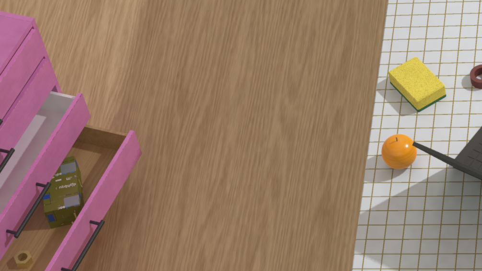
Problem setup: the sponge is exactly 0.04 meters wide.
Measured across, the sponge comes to 0.04 meters.
